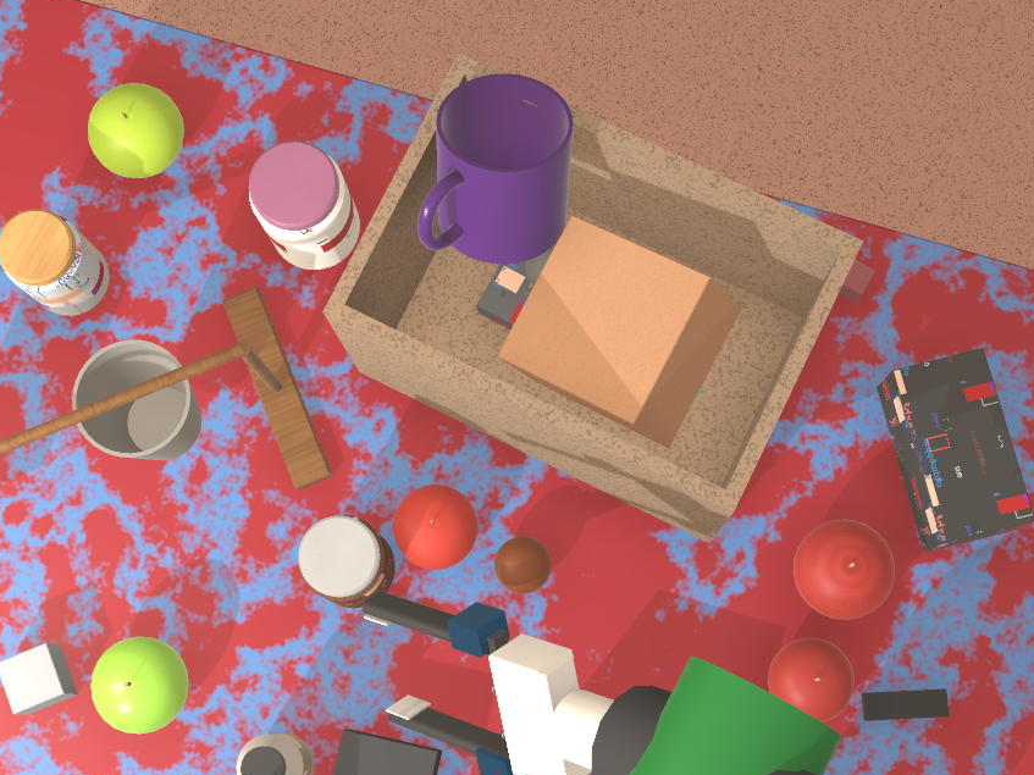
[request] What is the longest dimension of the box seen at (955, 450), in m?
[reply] 0.13
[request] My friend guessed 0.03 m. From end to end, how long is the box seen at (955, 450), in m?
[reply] 0.13
